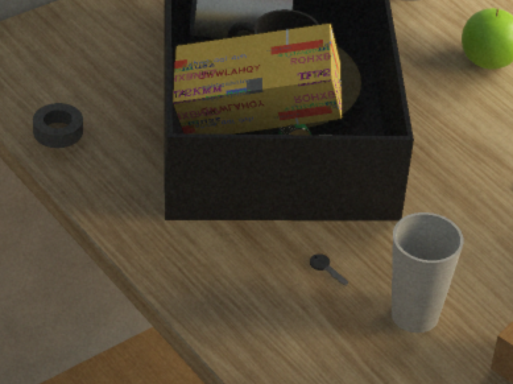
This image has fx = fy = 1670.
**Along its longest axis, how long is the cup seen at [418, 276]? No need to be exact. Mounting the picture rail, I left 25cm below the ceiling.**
approximately 12cm

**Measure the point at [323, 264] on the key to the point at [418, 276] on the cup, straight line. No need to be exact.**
approximately 16cm

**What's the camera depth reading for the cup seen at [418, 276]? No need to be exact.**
approximately 166cm

